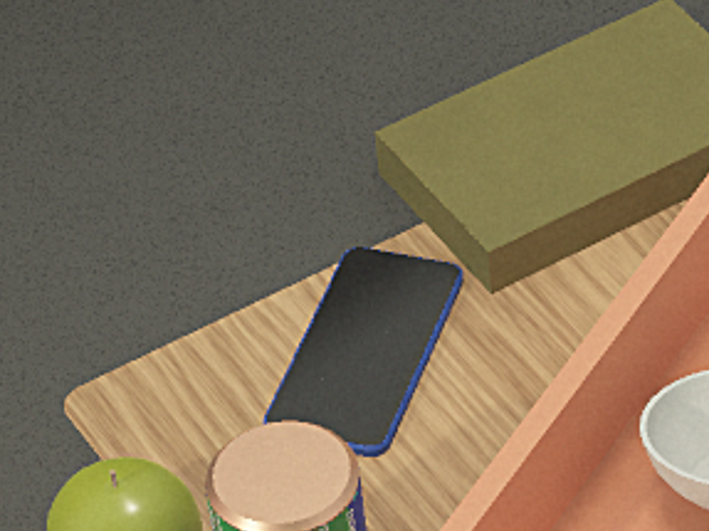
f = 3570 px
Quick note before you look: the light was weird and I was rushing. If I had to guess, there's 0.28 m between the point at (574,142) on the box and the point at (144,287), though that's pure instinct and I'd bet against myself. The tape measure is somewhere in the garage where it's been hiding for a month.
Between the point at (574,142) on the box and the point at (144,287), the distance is 0.25 m.
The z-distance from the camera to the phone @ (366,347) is 1.92 m.
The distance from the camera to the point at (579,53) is 2.03 m.
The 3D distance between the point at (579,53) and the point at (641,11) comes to 0.05 m.
